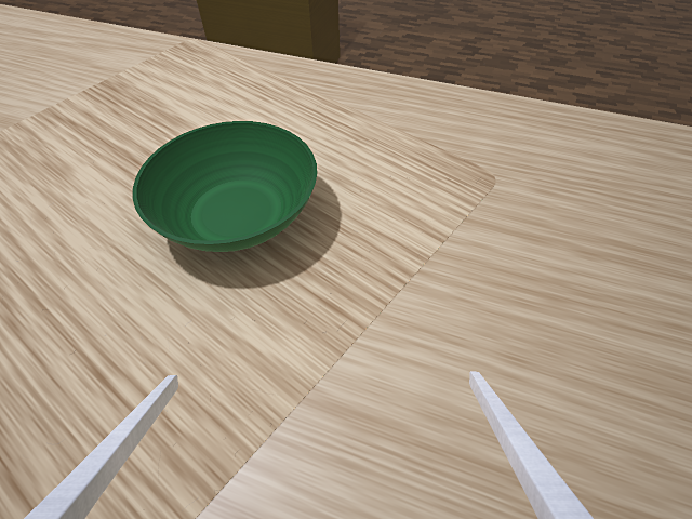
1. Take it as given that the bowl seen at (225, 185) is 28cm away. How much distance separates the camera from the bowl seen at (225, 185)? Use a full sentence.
Seen from the camera, the bowl seen at (225, 185) lies at a depth of 28cm.
